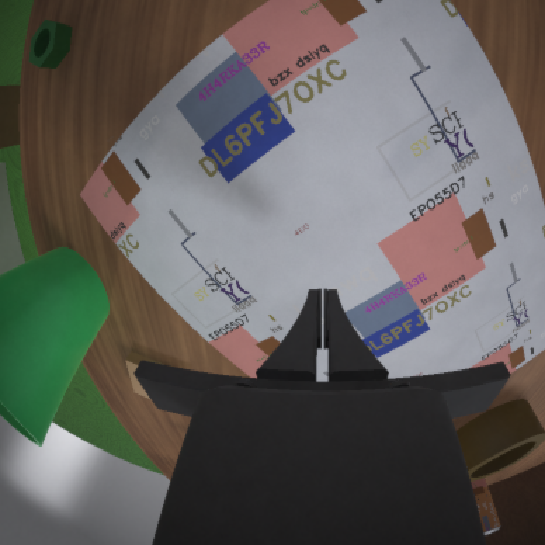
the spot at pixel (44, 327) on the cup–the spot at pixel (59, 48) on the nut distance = 14.3 cm.
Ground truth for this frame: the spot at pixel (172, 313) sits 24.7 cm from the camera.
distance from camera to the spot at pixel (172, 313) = 24.7 cm.
